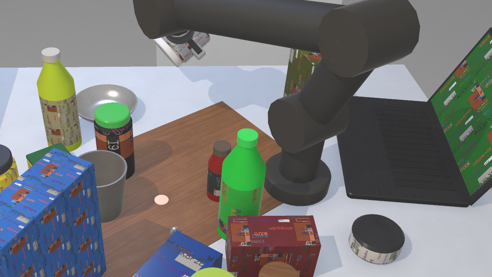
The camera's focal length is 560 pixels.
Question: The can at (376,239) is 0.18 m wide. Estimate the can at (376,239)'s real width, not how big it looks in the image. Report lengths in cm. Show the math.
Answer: Physical size = 18.0 cm (given)
So the width is 18.0 cm.
